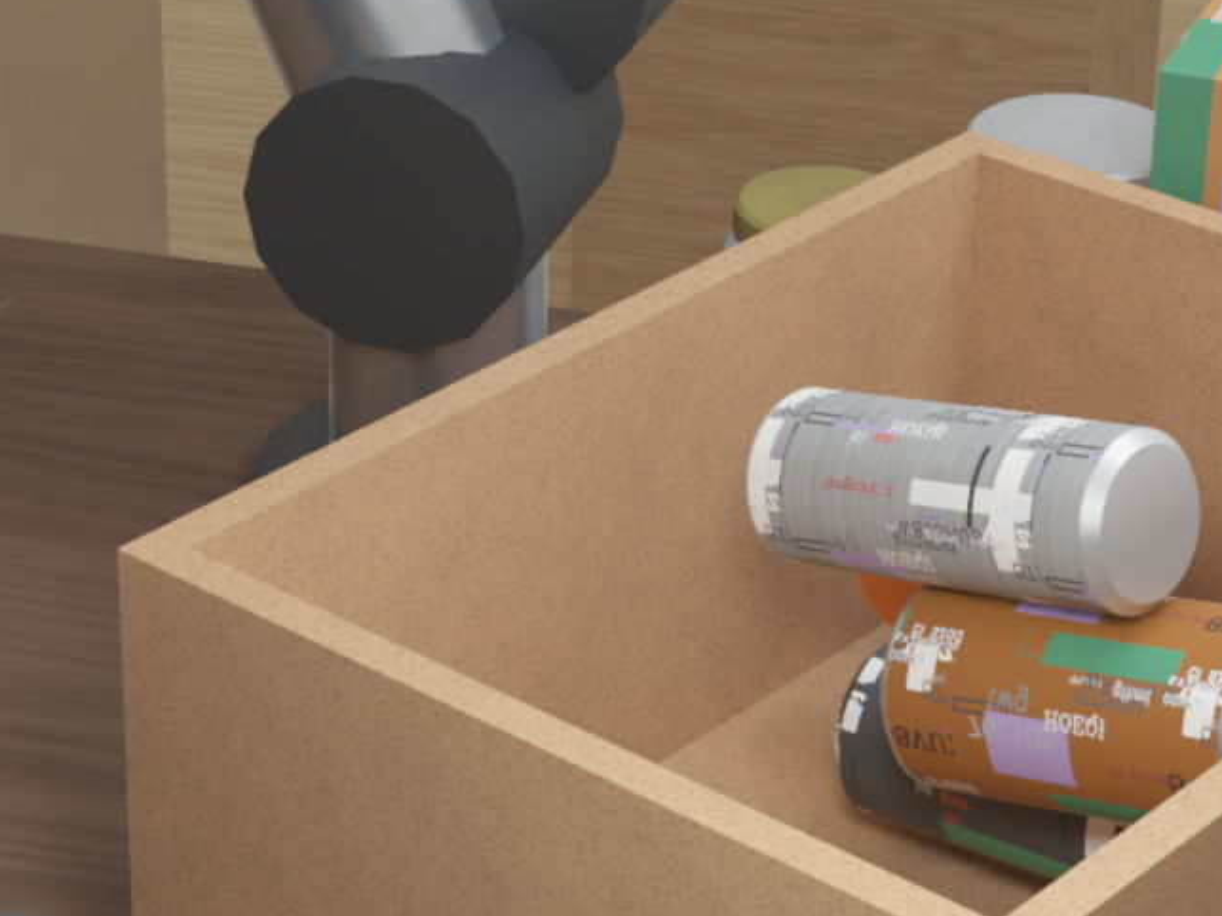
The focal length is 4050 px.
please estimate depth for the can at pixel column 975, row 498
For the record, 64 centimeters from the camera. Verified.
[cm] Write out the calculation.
Depth = 64.0 cm (from the question)
There's nothing to calculate: the depth is 64.0 cm.
